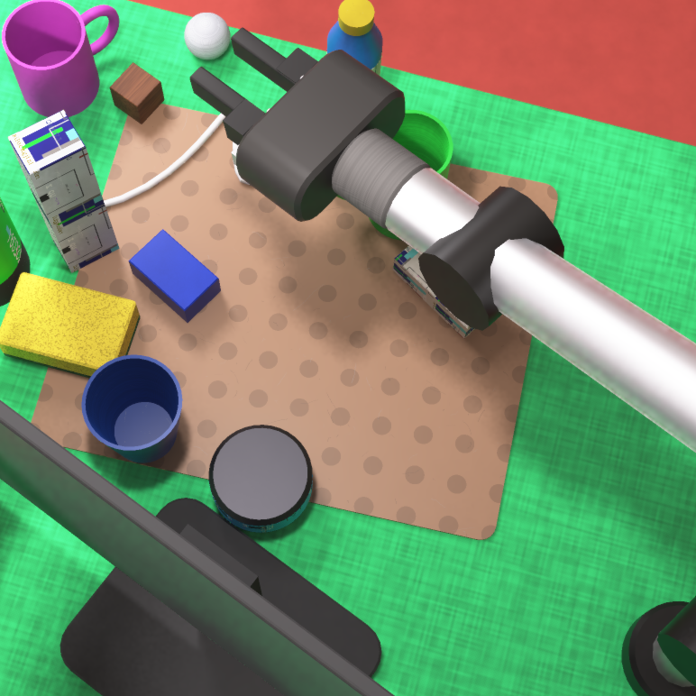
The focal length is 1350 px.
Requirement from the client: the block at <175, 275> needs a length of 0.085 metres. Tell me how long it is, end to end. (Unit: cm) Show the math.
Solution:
Depth ≈ 116.8 cm
Endpoints: (143, 247), (207, 304)
Span in the image = √((207 - 143)² + (304 - 247)²) = 86 px
Physical span = depth × span in the image / focal length = 116.8 × 86 / 1350 = 7.4 cm
